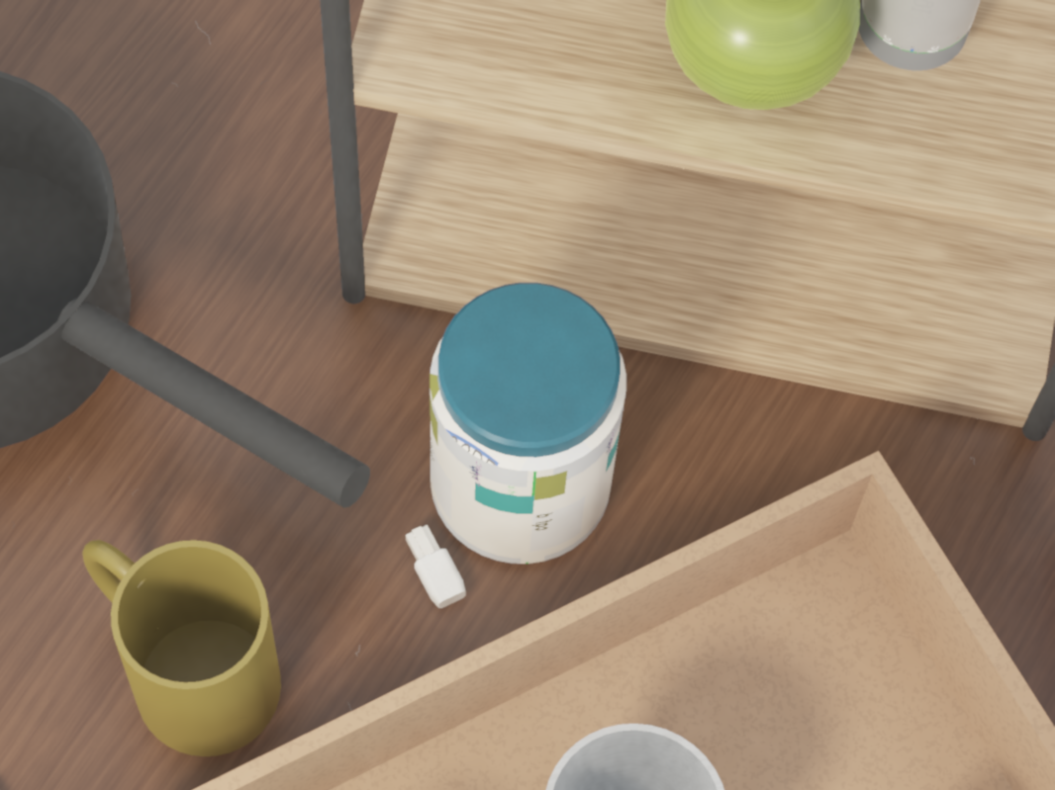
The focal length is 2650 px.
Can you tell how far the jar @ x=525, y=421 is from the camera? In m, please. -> 1.167
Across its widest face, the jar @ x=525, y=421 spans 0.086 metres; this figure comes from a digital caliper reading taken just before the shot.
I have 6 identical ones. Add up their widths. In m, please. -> 0.516
